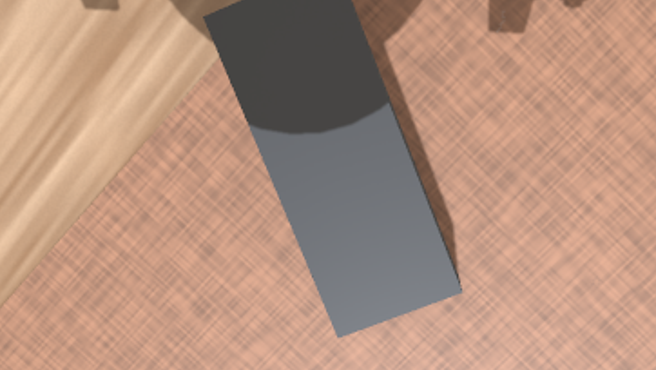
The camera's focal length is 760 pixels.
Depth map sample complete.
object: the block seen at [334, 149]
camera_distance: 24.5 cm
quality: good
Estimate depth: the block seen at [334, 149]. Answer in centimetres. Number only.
24.5
